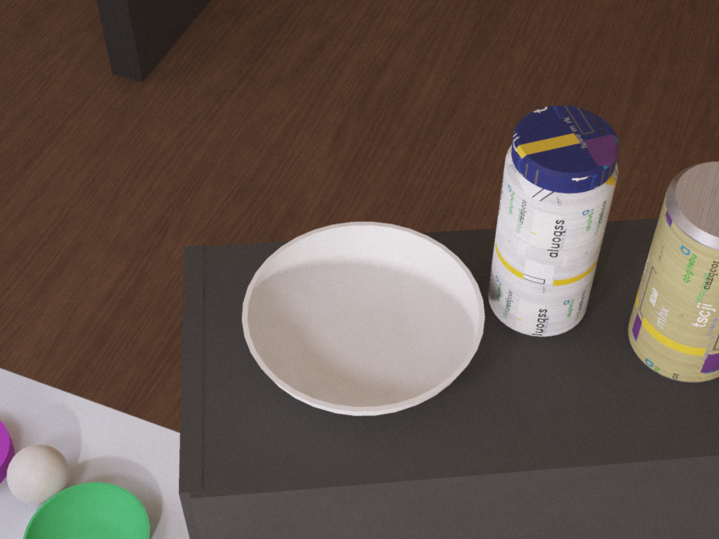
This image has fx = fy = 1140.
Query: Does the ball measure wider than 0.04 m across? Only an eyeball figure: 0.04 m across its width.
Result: yes
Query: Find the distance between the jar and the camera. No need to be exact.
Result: about 0.6 m
